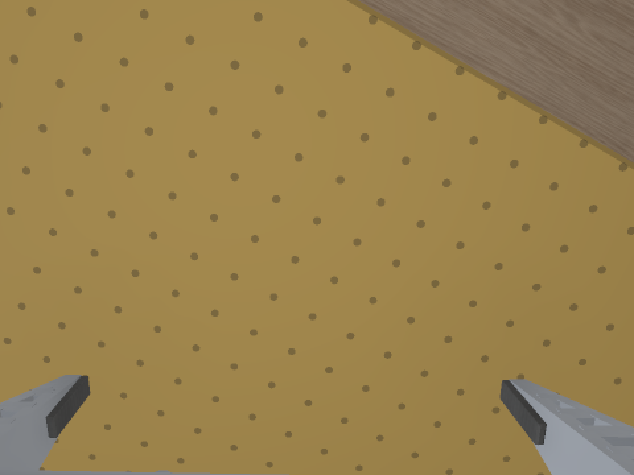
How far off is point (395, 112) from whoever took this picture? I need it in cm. ~12.5 cm
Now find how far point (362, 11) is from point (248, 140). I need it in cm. ~4.5 cm
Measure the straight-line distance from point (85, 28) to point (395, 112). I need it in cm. ~8.7 cm
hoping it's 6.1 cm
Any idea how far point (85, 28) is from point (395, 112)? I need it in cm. ~8.7 cm
